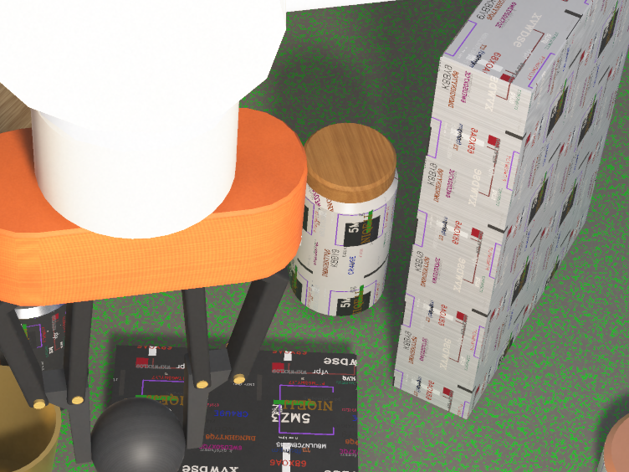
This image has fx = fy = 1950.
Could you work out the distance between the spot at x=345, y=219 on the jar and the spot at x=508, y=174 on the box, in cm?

16.8 cm

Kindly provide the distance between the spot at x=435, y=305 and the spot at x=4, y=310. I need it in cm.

50.6 cm

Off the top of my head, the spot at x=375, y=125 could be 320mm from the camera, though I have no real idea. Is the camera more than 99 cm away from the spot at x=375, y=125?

yes

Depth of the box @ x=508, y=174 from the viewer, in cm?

107.7 cm

